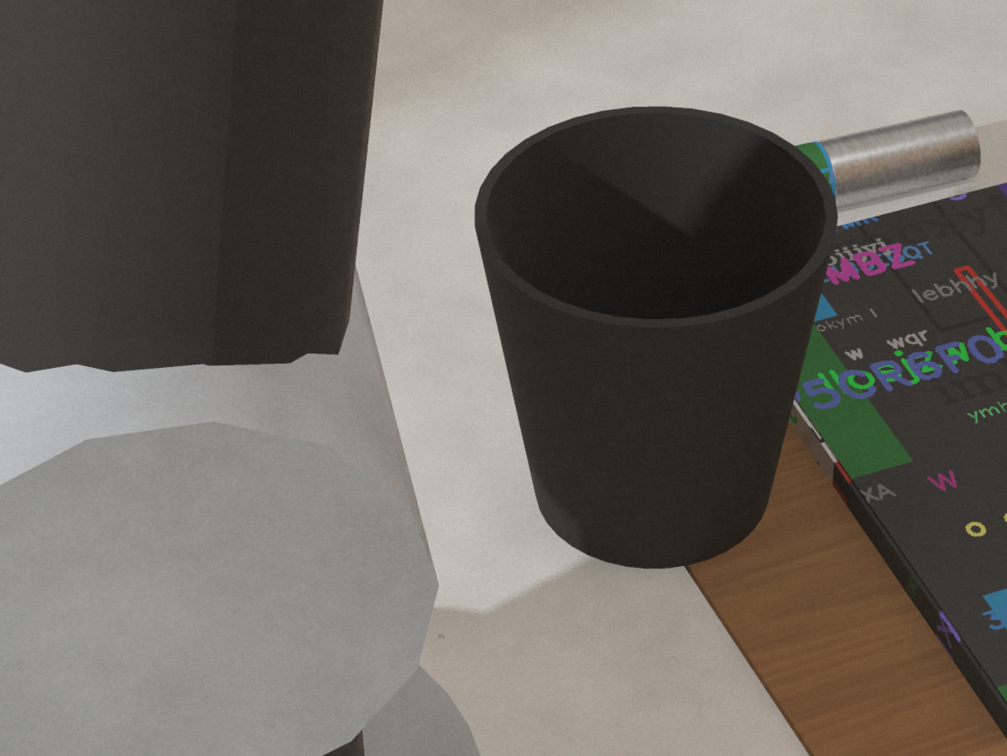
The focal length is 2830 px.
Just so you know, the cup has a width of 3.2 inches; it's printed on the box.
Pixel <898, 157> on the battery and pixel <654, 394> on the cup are 7.6 inches apart.
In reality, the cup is 3.2 inches wide.
